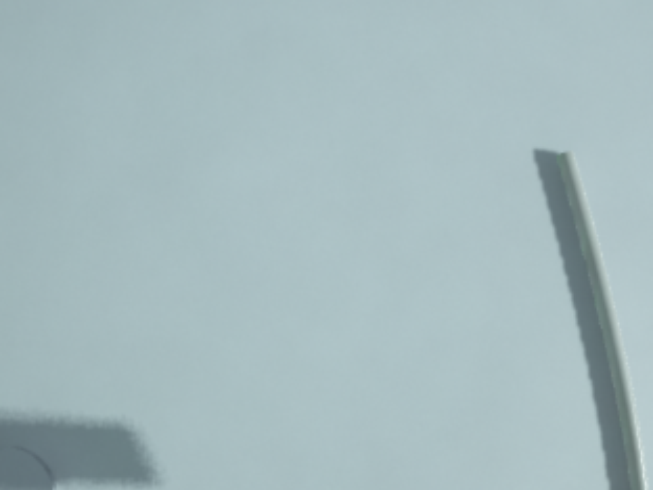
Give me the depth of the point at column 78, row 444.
Around 176 mm.
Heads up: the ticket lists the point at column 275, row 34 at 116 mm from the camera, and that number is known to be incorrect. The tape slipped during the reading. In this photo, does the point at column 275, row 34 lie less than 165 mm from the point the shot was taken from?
No.
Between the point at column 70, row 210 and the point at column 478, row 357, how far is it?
Around 138 mm.
